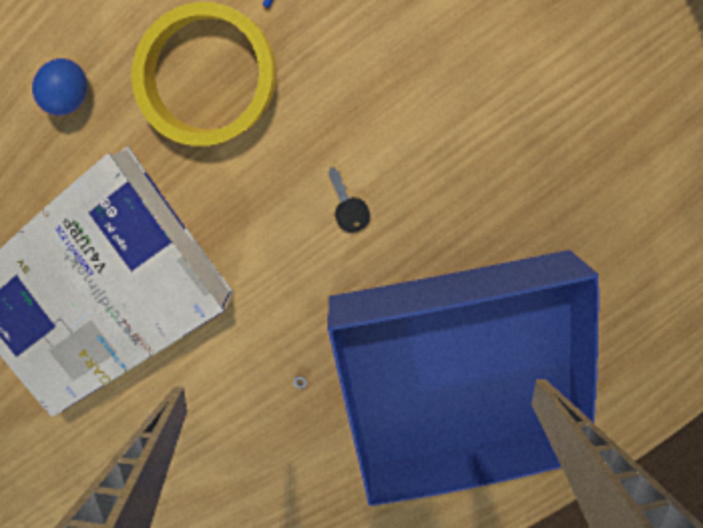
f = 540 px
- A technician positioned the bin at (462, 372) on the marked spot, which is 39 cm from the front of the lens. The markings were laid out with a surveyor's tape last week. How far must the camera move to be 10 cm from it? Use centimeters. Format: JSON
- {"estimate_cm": 29}
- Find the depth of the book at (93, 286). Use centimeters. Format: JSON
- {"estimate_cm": 33}
